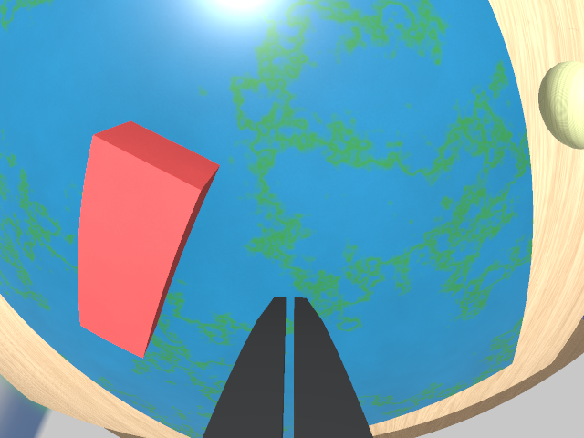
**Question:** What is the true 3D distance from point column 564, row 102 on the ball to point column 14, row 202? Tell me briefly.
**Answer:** My estimate is 28.4 cm.

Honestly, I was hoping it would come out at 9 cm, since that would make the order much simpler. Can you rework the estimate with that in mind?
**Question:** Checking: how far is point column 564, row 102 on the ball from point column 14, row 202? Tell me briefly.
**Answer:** Around 28.4 cm, point to point.

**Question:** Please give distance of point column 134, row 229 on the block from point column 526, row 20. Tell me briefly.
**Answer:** The distance is about 18.8 cm.

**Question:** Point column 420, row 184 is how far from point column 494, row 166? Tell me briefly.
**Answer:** Somewhere around 4.1 cm.

